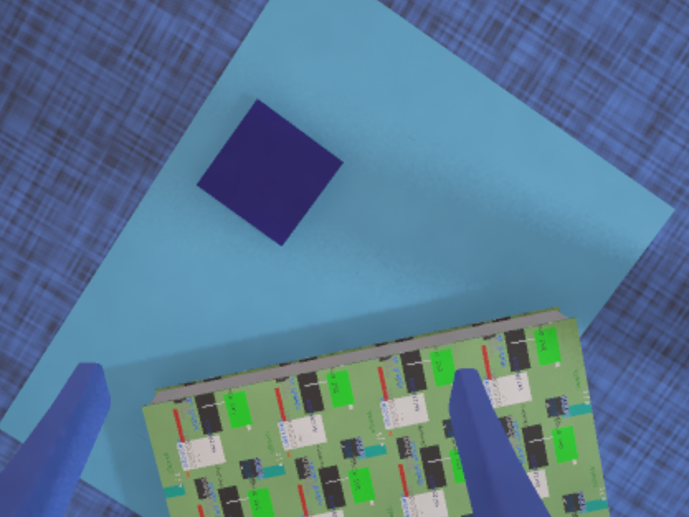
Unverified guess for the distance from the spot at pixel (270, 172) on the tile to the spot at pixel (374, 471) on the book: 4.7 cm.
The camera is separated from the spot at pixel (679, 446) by 31.8 cm.
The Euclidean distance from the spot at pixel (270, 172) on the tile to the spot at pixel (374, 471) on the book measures 16.3 cm.
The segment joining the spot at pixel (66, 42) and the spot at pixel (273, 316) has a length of 17.8 cm.
